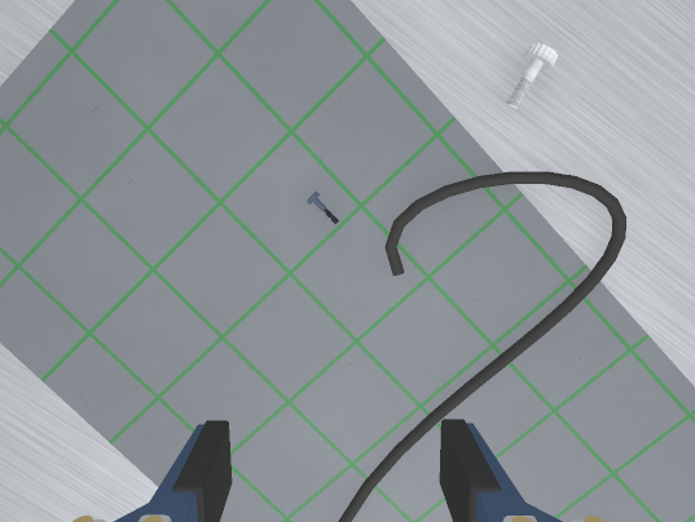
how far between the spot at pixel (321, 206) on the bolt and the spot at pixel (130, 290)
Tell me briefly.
Just about 11.3 centimetres.
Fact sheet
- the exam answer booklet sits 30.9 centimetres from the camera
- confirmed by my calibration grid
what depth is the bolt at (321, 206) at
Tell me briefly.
Maybe 23.5 centimetres.
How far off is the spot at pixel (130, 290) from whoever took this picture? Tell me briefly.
24.6 centimetres.
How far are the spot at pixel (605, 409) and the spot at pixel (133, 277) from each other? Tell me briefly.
26.5 centimetres
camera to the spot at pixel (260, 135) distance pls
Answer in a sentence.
I'd estimate 23.3 centimetres.
